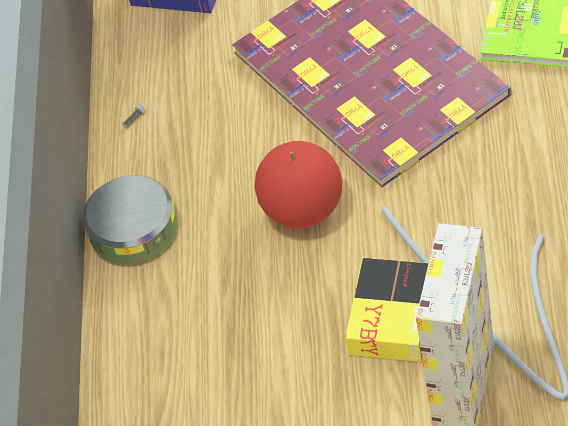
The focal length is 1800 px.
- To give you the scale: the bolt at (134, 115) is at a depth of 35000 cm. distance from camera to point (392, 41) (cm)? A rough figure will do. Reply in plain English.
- About 179 cm.
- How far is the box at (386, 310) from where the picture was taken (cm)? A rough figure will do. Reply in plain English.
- It's about 158 cm away.
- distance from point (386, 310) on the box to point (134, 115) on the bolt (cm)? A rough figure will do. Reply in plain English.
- That's roughly 36 cm.
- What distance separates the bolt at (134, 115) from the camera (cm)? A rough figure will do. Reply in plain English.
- That 35000 cm doesn't fit this picture. I'd estimate 179 cm.
